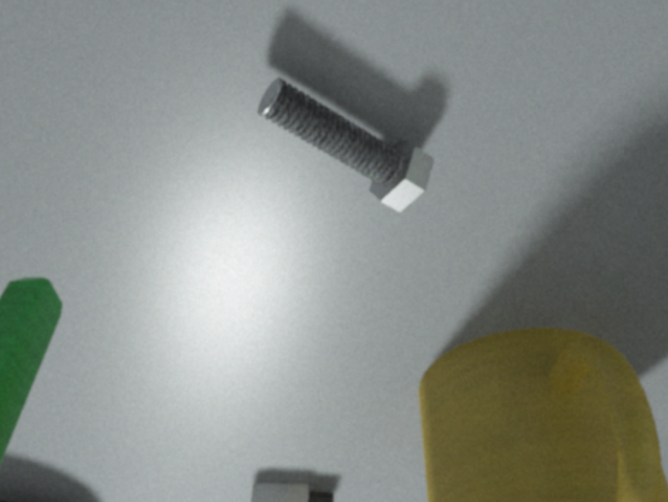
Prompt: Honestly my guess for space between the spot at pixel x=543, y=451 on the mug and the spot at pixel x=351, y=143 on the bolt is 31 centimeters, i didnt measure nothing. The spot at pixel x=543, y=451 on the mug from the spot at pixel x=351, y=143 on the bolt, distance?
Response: 11.3 centimeters

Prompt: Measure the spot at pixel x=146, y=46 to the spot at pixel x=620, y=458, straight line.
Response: 15 centimeters

